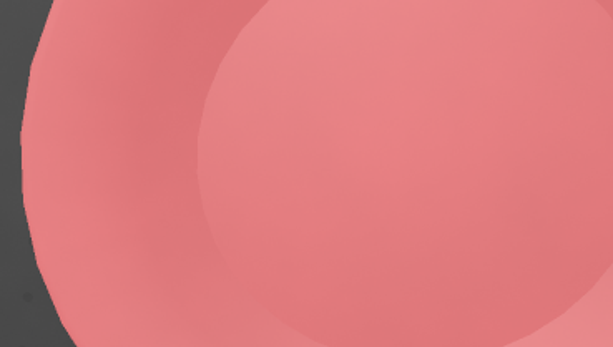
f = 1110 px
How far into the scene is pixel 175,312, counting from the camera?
It's 36.5cm away.
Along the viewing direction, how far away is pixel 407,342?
Roughly 37.9cm from the viewpoint.
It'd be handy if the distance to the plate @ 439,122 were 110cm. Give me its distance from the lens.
It's 35.3cm away.
